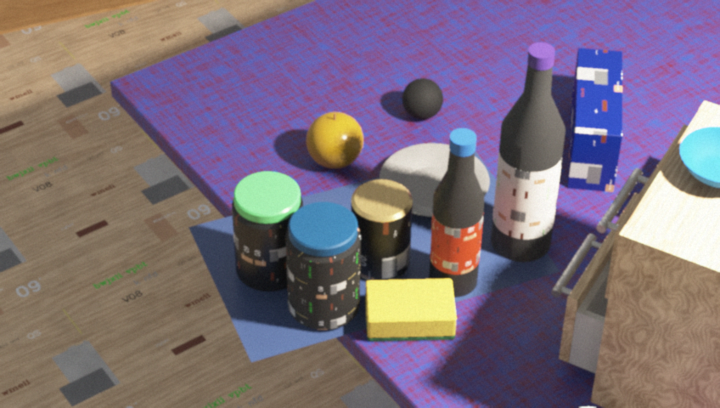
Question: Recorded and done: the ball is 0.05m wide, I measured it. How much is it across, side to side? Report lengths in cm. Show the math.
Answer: True span ≈ 5.0 cm (from the question)
There's nothing to calculate: the width is 5.0 cm.
